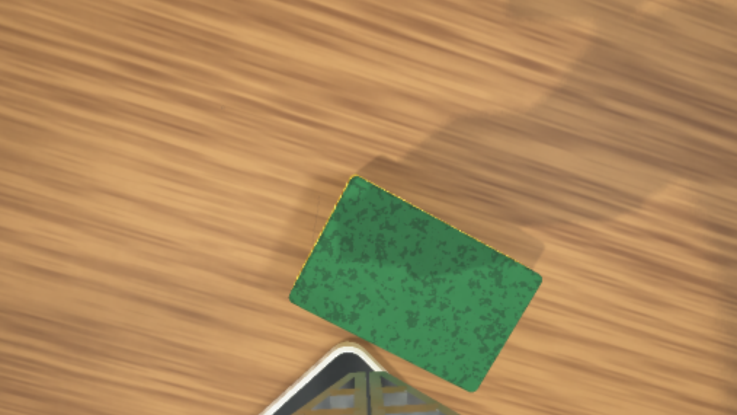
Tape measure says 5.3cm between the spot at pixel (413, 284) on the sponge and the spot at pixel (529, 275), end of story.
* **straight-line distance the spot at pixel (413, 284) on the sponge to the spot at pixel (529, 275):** 5.3cm
